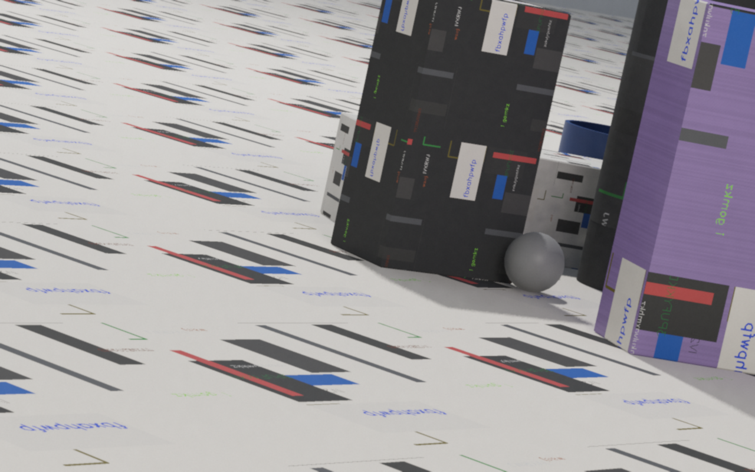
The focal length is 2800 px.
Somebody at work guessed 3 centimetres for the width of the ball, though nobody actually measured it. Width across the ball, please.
4 centimetres
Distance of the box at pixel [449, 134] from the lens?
166 centimetres
